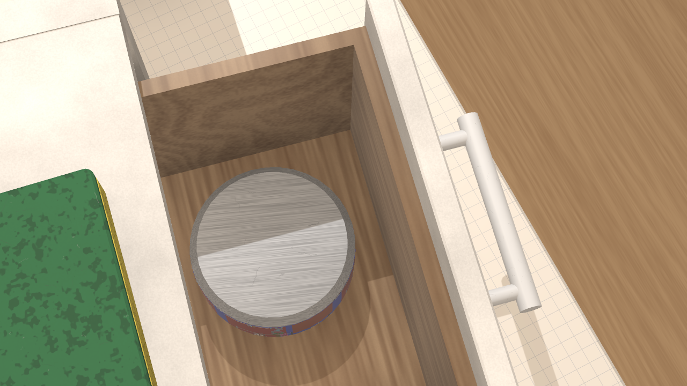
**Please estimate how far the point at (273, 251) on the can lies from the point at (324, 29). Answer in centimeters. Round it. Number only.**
16

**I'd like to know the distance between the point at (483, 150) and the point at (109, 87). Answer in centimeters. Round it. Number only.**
19

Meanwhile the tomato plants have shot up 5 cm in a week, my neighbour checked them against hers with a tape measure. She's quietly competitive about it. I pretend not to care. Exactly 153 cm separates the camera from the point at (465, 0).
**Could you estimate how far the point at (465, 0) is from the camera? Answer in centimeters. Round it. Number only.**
153

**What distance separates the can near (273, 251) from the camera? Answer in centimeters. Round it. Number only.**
54

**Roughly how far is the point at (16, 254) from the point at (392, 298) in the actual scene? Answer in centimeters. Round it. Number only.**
22

